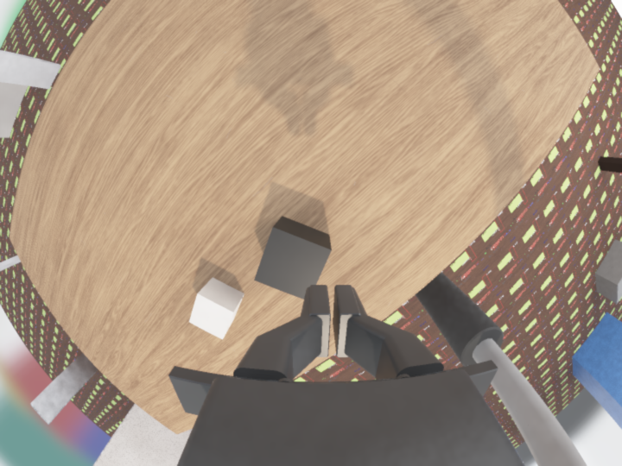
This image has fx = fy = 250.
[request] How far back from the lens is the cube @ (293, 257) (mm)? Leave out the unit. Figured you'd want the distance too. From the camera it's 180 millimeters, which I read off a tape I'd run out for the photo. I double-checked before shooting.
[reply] 180
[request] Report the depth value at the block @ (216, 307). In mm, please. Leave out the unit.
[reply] 203
